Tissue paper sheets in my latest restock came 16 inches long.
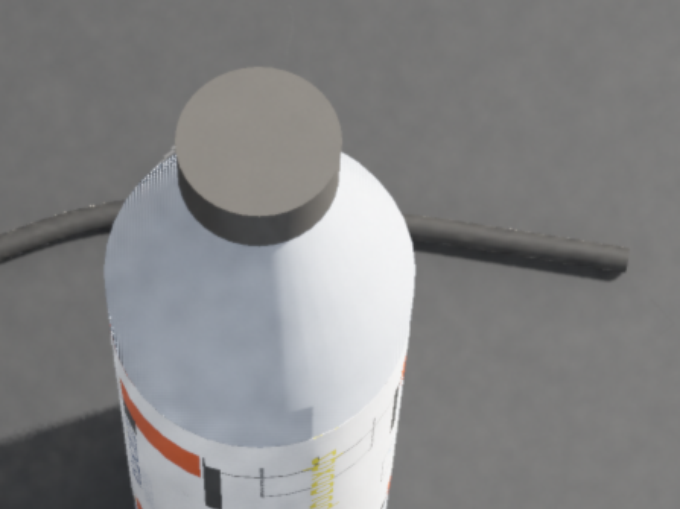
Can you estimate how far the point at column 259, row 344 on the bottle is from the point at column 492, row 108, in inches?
8 inches
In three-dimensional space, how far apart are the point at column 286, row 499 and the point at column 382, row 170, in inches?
5.6 inches
